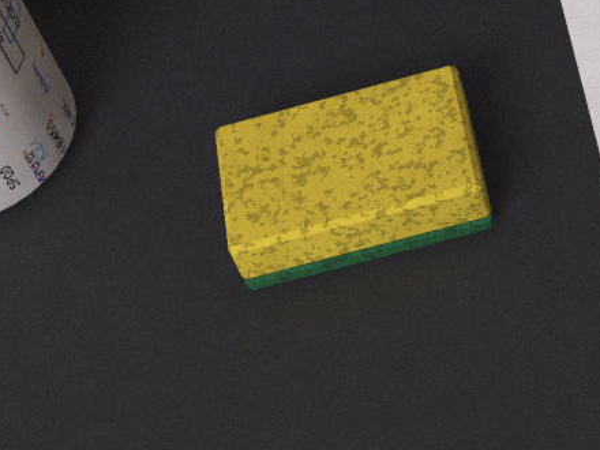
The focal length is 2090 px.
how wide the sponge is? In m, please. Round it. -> 0.06 metres
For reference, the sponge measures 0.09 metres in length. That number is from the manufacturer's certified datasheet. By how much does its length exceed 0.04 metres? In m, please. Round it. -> That comes to 0.05 metres.
